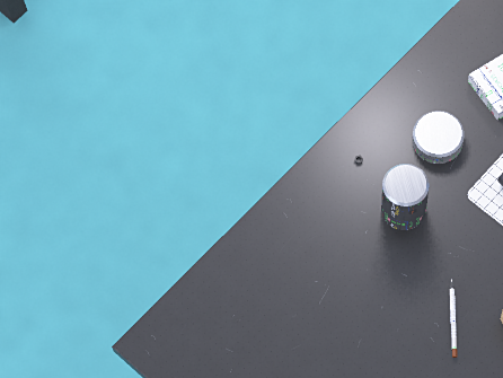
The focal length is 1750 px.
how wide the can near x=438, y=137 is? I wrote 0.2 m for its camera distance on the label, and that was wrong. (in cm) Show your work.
Distance from the camera ≈ 289.7 cm
Endpoints: (413, 137), (462, 137)
Size in the image = 462 − 413 = 49 px
Real size = distance from the camera × size in the image / focal length = 289.7 × 49 / 1750 = 8.1 cm
